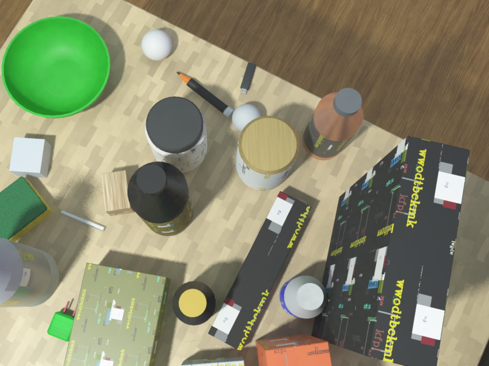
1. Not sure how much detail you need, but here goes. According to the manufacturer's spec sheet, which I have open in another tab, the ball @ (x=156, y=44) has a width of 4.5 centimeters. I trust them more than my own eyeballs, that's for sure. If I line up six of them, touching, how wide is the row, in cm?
27 centimeters.
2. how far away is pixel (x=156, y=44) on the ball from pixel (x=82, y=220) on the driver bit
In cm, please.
28.4 centimeters.
